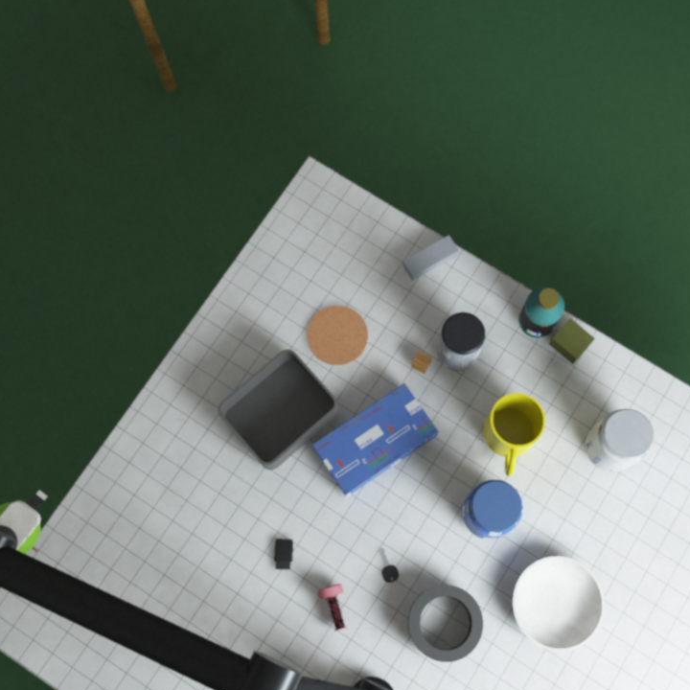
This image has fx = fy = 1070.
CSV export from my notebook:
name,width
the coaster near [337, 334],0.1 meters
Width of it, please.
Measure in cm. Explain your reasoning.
Actual span = 10.0 cm, as given
No estimate is needed, so the answer is 10.0 cm.
